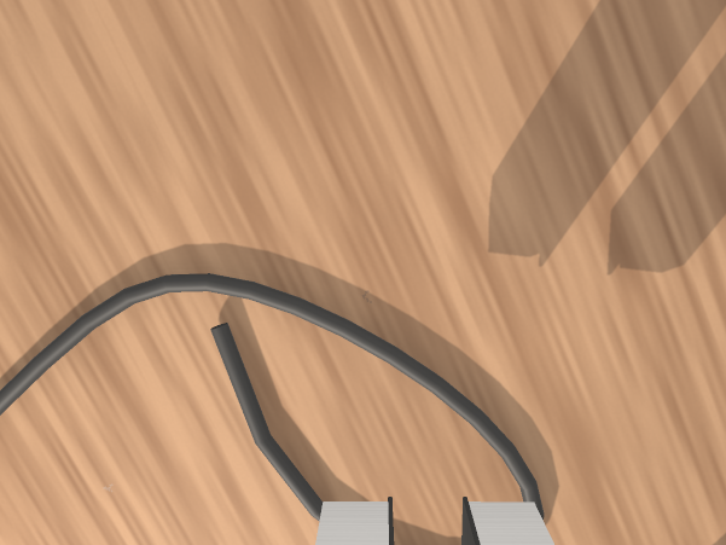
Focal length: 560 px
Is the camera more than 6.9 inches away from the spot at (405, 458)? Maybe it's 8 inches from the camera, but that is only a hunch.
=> no
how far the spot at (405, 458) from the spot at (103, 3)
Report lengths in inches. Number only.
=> 5.3
